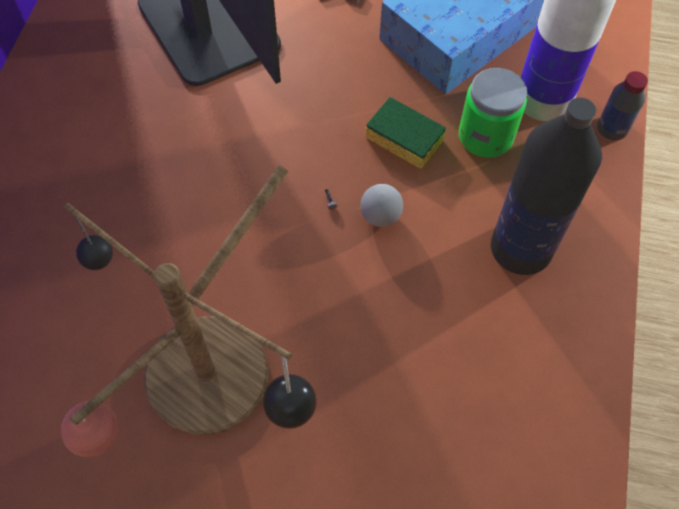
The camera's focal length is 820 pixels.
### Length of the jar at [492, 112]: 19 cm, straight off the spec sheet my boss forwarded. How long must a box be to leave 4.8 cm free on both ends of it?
28.6 cm

